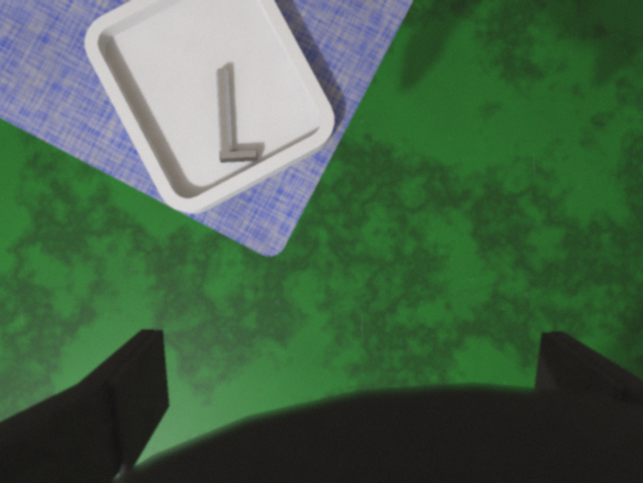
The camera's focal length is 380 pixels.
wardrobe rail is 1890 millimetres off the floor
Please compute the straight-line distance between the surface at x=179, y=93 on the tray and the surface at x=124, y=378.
211 millimetres
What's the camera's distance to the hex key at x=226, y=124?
235 millimetres
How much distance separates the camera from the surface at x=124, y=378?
78 millimetres
